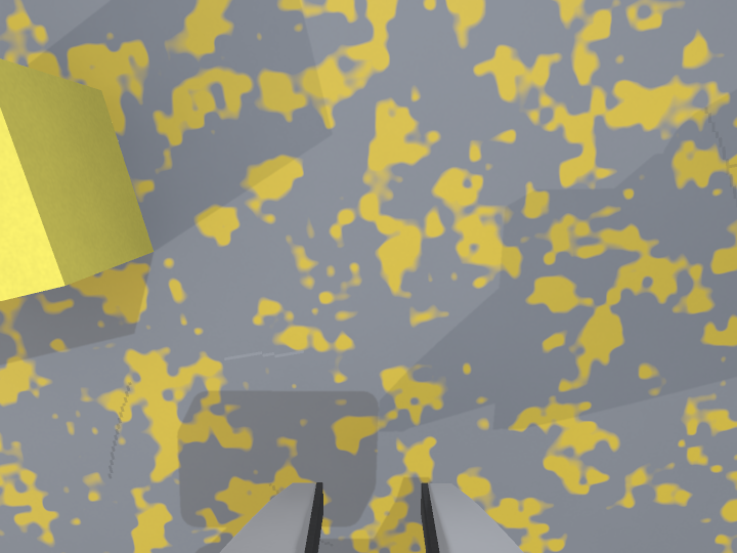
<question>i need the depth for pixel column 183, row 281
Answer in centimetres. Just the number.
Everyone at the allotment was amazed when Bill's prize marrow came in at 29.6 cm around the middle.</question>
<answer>11.5</answer>
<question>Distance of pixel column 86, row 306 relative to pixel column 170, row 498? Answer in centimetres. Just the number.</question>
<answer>5</answer>
